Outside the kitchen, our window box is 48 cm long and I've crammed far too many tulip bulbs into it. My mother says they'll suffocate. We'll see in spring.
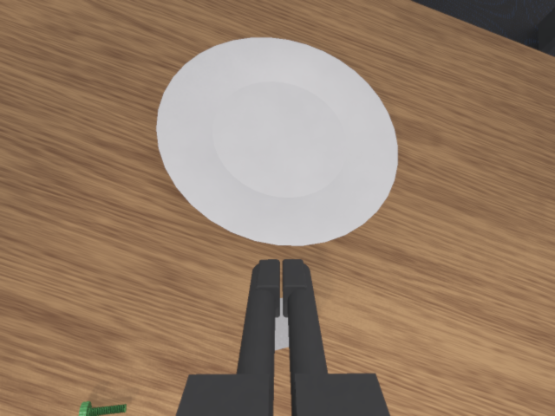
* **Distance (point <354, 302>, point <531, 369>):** 18 cm.
